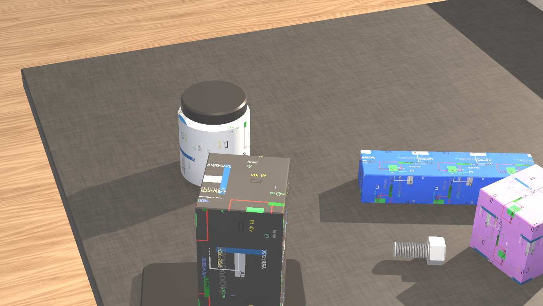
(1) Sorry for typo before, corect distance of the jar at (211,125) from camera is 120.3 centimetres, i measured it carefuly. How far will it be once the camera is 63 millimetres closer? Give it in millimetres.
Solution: 1140 millimetres
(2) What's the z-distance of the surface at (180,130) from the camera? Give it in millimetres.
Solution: 1234 millimetres
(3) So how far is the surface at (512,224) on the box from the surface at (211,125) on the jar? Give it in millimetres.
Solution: 402 millimetres
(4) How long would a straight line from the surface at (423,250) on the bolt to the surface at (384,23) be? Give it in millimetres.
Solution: 671 millimetres
